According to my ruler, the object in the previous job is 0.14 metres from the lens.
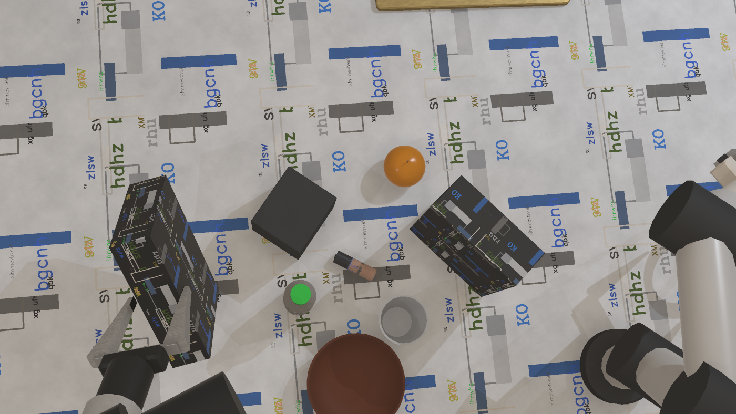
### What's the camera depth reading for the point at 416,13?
1.521 metres.

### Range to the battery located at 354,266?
1.414 metres.

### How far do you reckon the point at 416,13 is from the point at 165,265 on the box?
0.649 metres.

